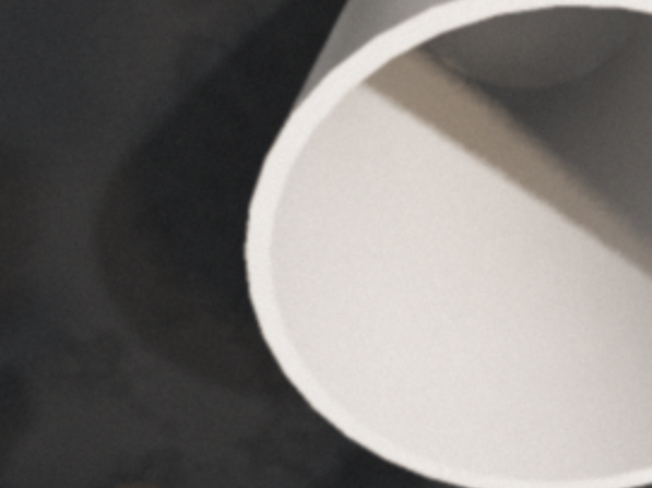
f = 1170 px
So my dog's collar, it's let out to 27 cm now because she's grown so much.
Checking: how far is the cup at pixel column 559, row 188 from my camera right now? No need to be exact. Approximately 22 cm.
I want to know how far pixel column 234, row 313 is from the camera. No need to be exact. Approximately 30 cm.
